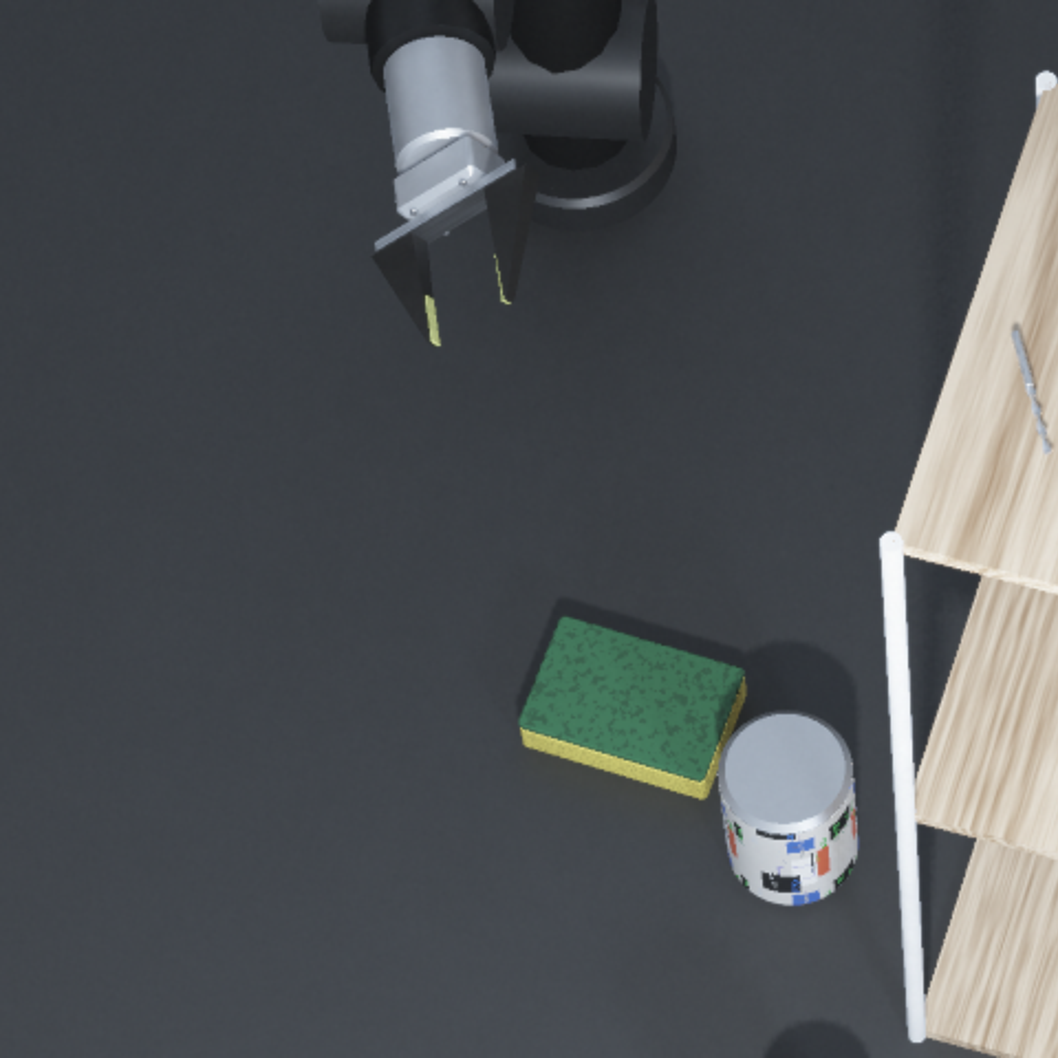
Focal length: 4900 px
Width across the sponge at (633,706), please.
8 centimetres
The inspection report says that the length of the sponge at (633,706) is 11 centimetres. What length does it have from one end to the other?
11 centimetres
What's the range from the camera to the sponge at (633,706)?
265 centimetres
